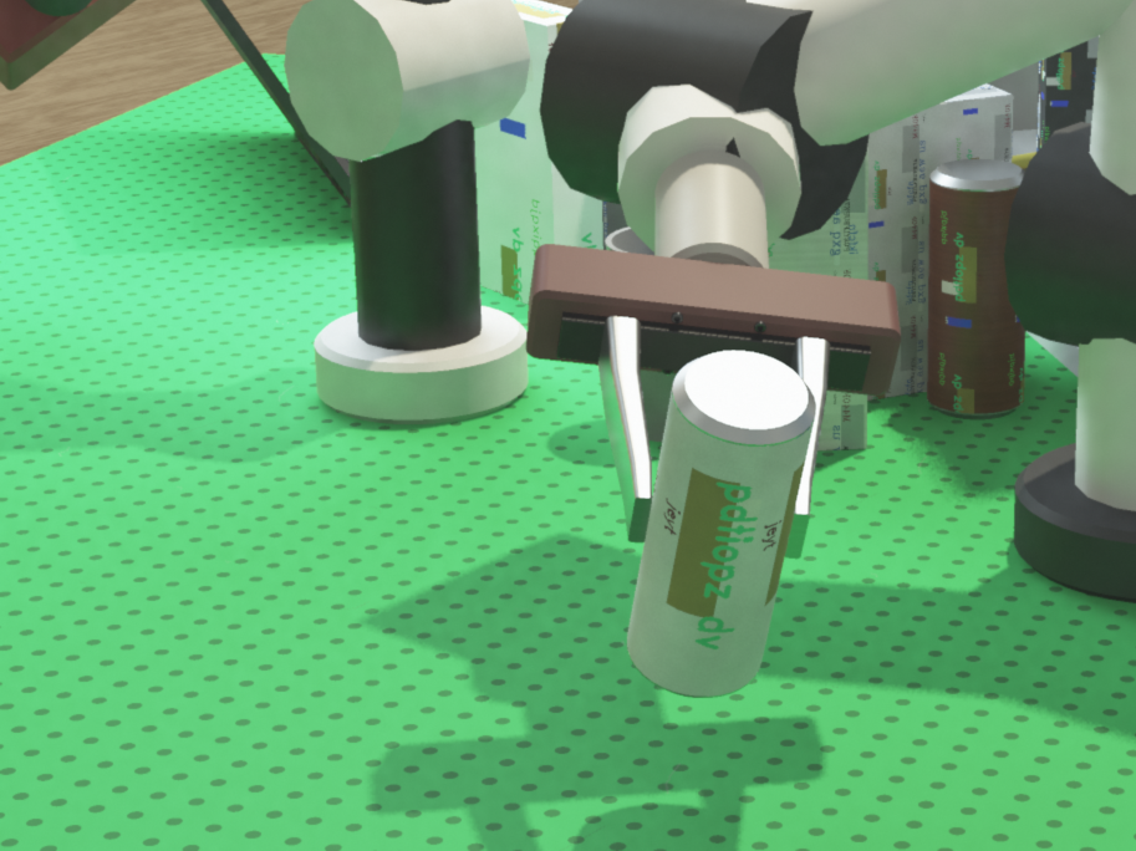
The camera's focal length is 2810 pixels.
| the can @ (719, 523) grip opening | 5.1 cm |
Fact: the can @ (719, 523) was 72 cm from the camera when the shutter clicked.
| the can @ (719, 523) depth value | 72 cm |
